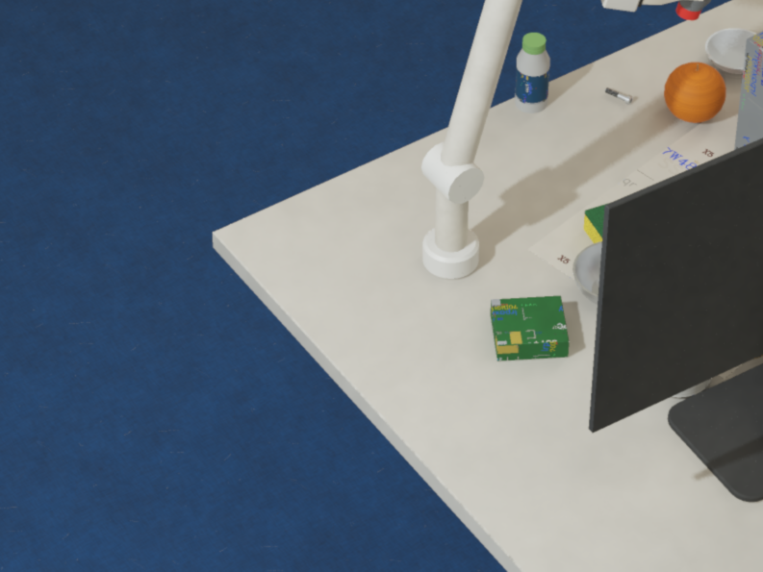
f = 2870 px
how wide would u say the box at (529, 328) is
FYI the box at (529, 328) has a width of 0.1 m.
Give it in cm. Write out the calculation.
Real size = 10.0 cm (from the question)
No estimate is needed, so the answer is 10.0 cm.
